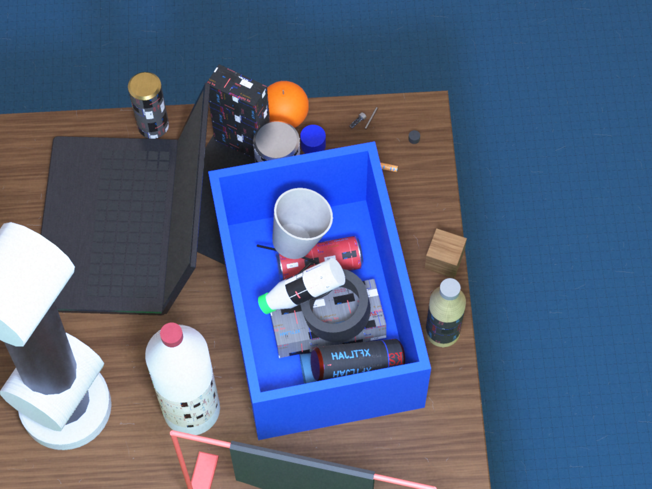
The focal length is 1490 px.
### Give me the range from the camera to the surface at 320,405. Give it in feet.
7.2

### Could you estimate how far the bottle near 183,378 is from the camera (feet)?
6.7

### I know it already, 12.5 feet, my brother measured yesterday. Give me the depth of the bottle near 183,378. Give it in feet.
12.5

